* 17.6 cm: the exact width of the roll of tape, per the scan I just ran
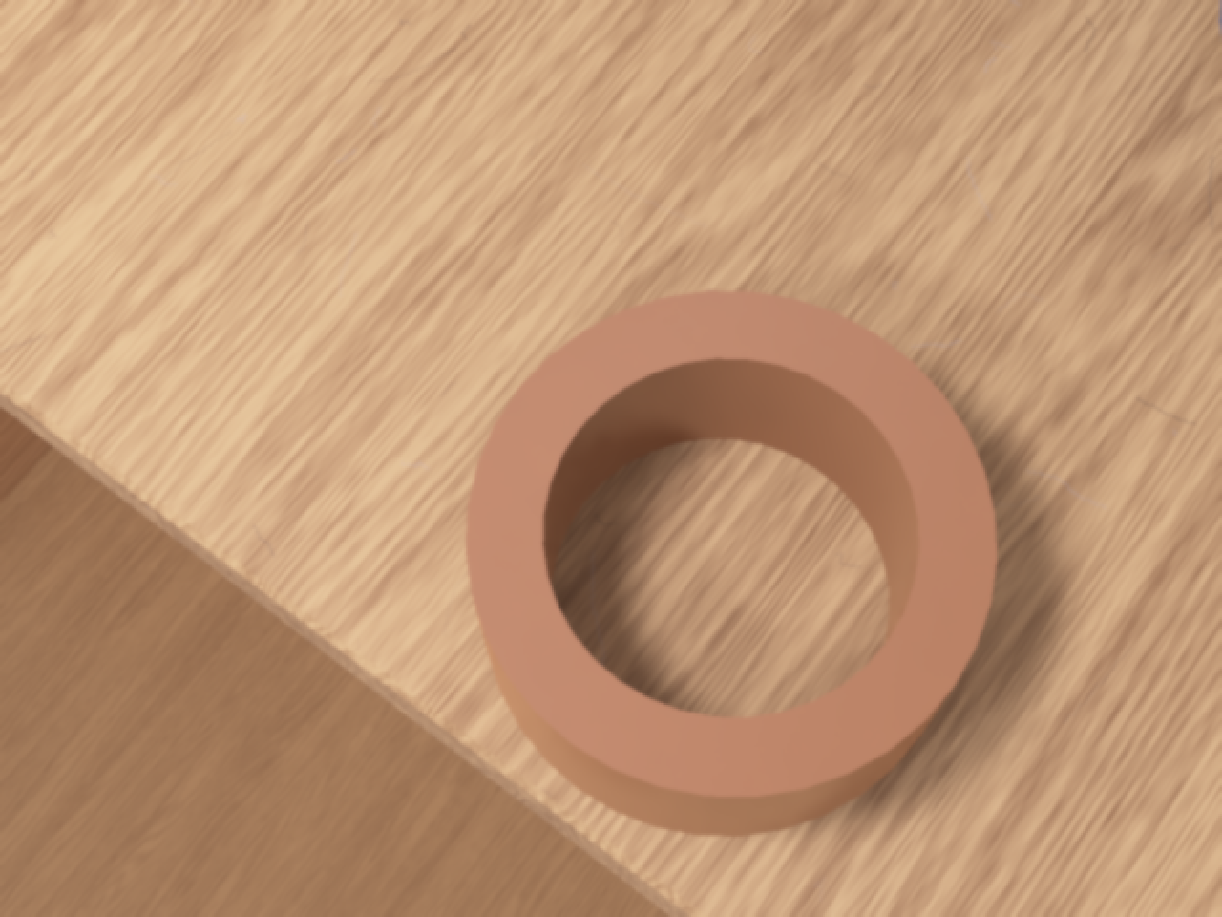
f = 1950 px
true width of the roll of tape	17.6 cm
